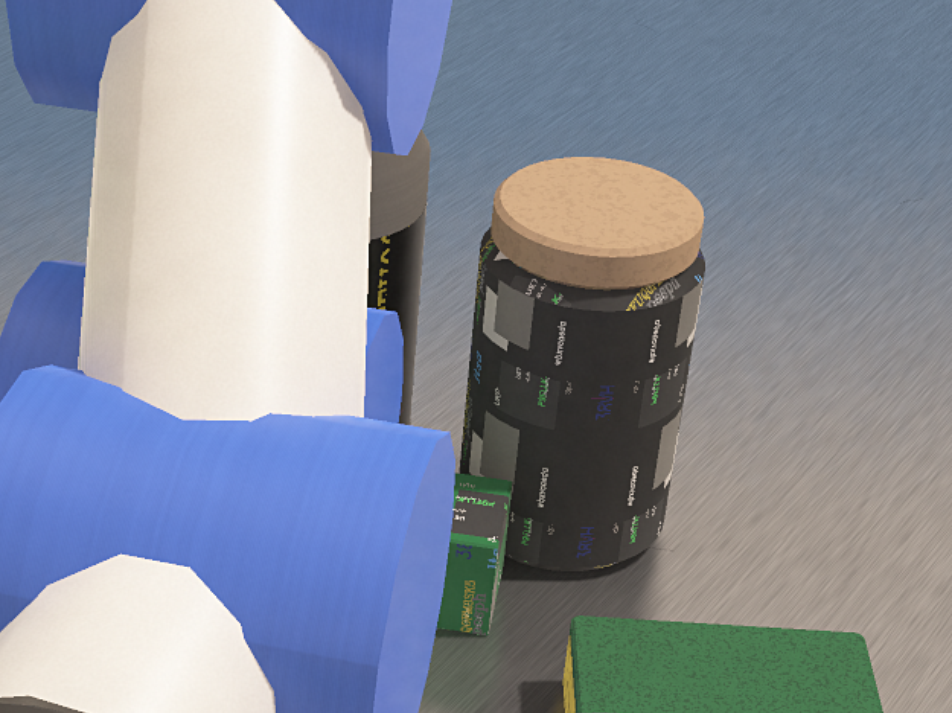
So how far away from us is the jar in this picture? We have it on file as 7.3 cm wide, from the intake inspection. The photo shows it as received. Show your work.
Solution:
True size = 7.3 cm (from the question)
Edges: (471, 353), (687, 375)
Apparent size = √((687 - 471)² + (375 - 353)²) = 217 px
Focal length ≈ 2180 px
Distance from the camera = focal length × true size / apparent size = 2180 × 7.3 / 217 = 73.3 cm
